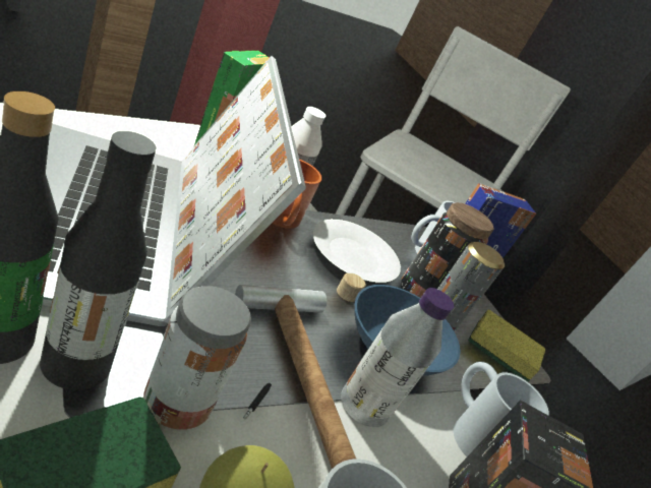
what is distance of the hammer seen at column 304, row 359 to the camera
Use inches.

22.9

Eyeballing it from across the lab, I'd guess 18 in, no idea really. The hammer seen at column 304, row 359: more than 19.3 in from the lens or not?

yep

